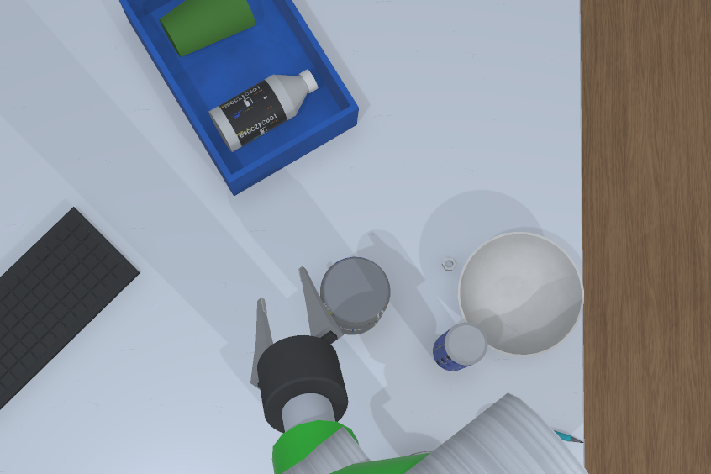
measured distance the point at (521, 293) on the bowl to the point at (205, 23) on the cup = 0.56m
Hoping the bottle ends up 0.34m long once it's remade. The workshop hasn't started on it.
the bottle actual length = 0.15m
